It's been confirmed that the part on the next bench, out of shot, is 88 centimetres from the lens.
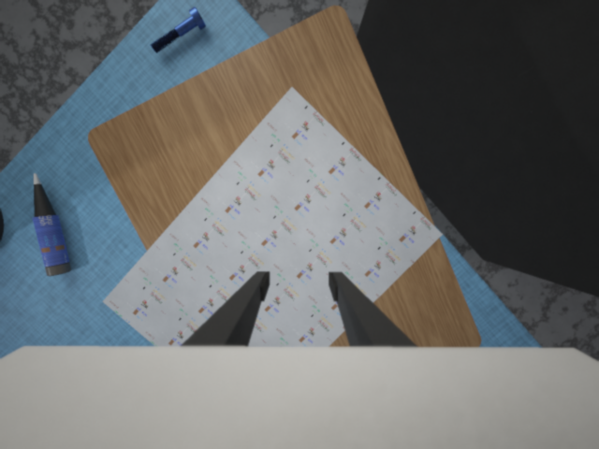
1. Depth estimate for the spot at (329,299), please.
Looks like 24 centimetres.
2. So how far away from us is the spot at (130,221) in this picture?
Depth: 24 centimetres.
